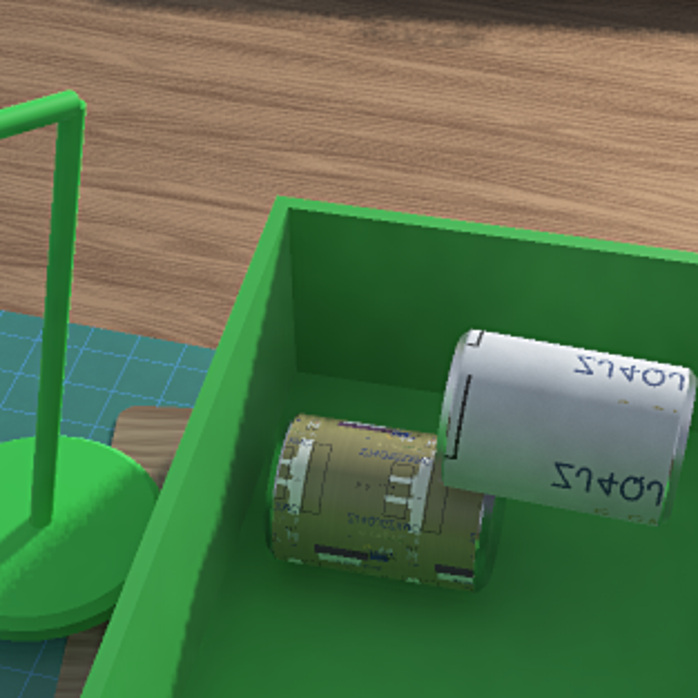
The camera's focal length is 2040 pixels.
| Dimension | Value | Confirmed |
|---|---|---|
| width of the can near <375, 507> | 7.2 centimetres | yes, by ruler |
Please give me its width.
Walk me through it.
Physical size = 7.2 cm (given)
No estimate is needed, so the answer is 7.2 cm.
